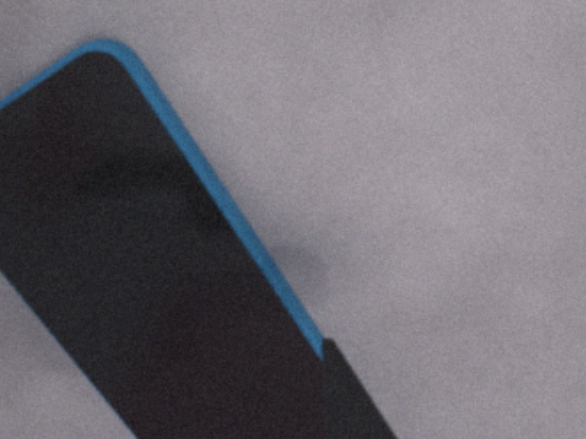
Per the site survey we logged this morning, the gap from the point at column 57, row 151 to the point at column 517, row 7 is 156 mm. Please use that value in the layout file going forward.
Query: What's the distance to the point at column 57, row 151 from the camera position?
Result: 212 mm.
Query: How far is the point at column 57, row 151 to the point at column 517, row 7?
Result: 156 mm.
